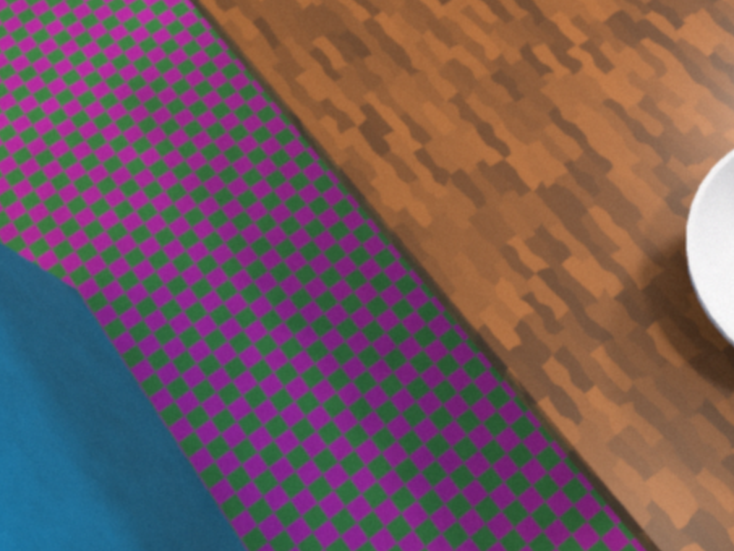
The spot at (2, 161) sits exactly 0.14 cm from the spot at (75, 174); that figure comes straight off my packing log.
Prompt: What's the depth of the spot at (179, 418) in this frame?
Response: 1.102 metres

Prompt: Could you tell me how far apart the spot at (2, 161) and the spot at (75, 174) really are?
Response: Roughly 0.136 metres. The 0.14 cm figure must have the wrong number or unit.

